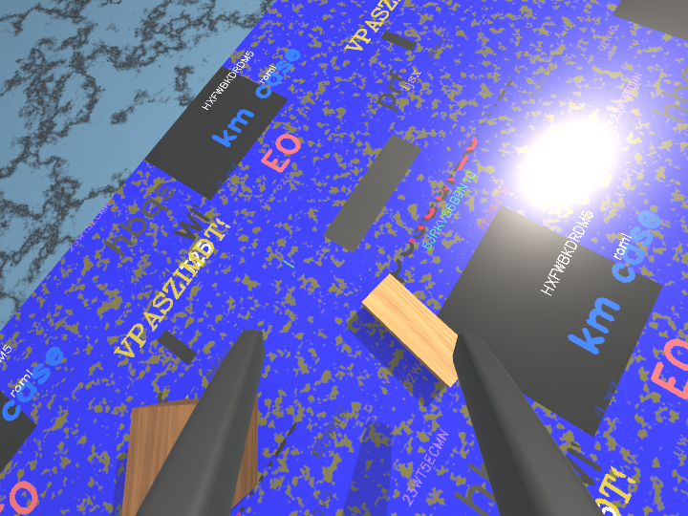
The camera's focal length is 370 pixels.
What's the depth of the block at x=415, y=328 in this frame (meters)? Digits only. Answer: 0.198
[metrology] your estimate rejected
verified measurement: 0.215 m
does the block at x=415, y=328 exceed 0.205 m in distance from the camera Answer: Yes
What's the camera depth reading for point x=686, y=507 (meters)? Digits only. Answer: 0.194
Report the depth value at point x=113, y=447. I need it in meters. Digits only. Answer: 0.232
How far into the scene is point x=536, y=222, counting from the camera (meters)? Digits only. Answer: 0.245
